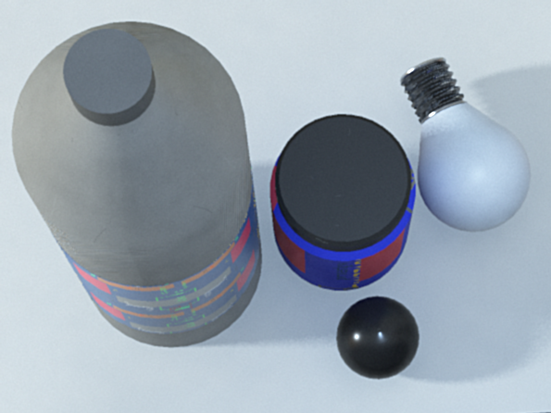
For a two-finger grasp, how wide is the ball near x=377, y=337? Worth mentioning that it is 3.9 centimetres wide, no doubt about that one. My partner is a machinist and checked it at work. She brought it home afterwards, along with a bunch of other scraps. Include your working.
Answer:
True size ≈ 3.9 cm (as stated)
No estimate is needed, so the answer is 3.9 cm.
